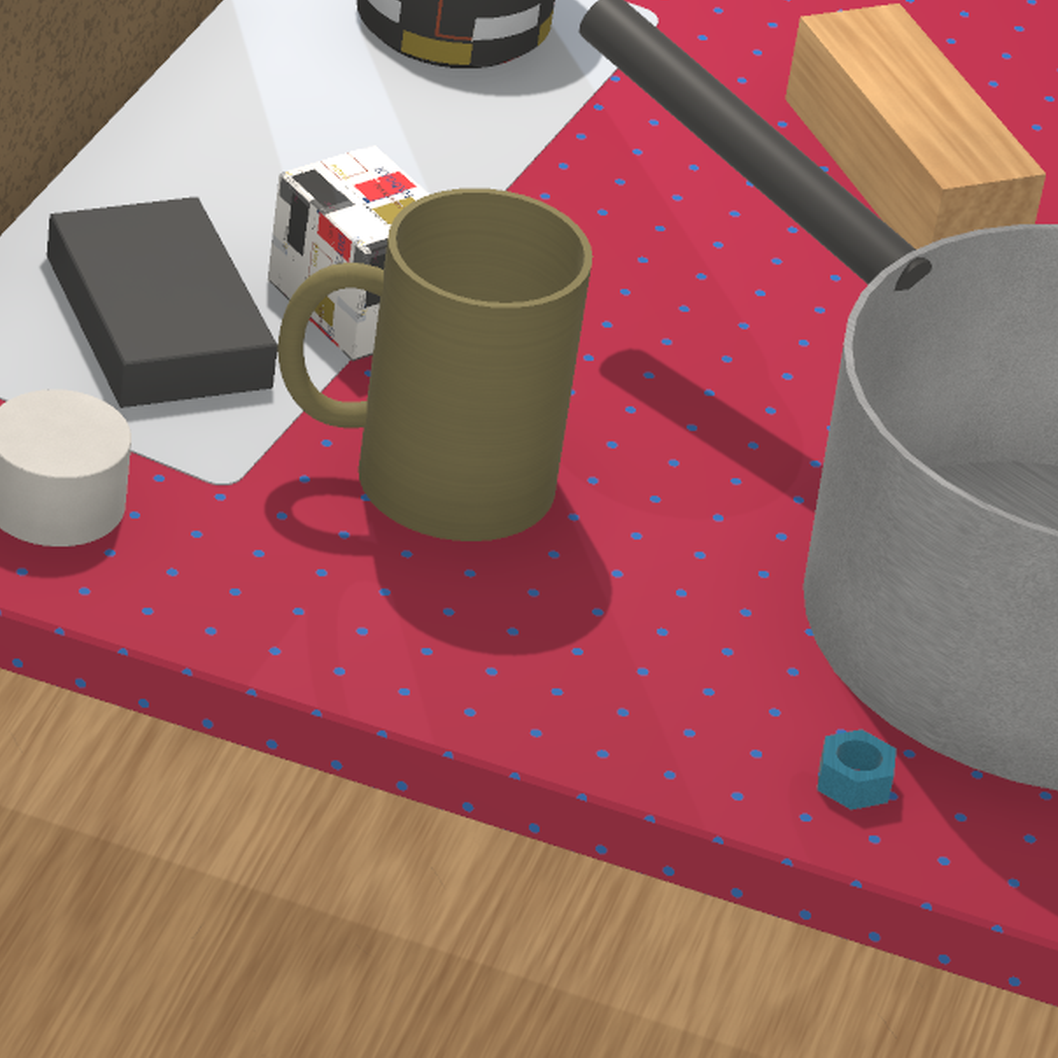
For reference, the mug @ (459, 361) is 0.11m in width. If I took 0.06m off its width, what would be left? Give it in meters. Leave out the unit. 0.05
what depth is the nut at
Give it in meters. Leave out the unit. 1.67
